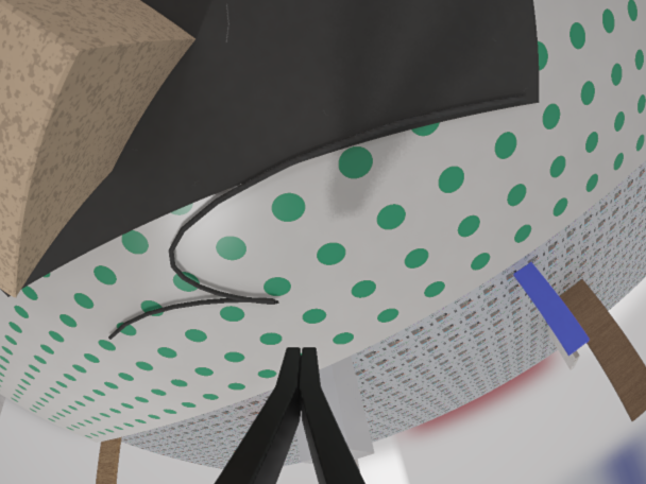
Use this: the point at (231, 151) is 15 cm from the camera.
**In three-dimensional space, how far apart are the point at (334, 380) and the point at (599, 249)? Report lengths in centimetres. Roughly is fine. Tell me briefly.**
250 cm

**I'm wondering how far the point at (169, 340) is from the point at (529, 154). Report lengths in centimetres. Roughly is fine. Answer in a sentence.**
It comes to 33 cm.

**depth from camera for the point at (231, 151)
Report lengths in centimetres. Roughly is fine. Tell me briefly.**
From what you told me, 15 cm.

